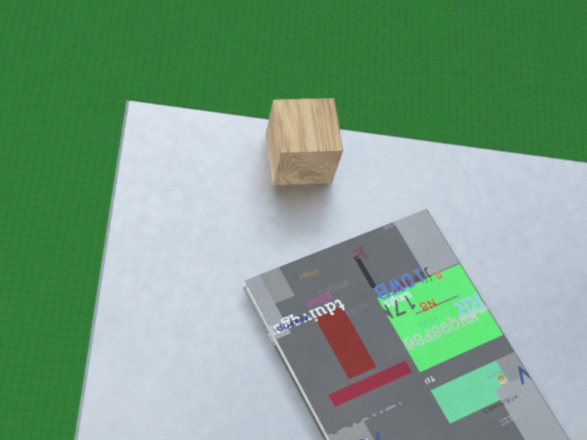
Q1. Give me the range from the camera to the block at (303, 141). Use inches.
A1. 30.5 in

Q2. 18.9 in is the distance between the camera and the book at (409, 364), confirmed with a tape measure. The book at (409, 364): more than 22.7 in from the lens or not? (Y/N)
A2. N

